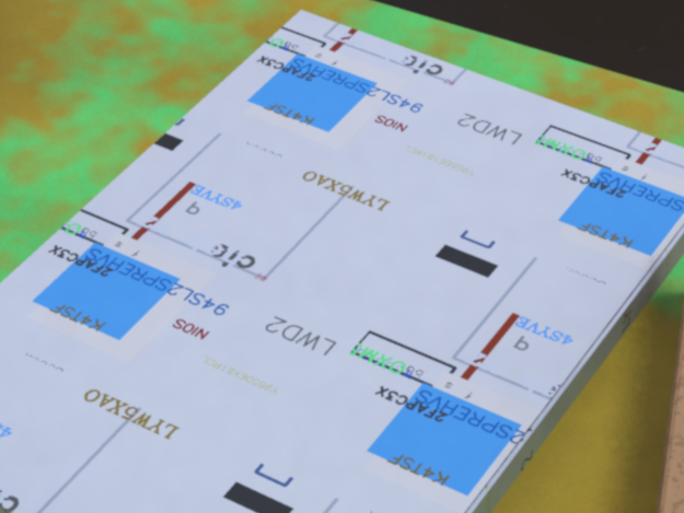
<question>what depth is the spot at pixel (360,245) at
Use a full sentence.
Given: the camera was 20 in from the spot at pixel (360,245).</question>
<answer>The spot at pixel (360,245) is at a depth of 20 in.</answer>
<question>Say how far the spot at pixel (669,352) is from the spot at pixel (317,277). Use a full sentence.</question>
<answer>The spot at pixel (669,352) and the spot at pixel (317,277) are 3.2 in apart.</answer>
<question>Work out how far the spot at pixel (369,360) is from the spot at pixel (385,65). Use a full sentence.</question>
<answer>A straight line from the spot at pixel (369,360) to the spot at pixel (385,65) would be 4.3 in long.</answer>
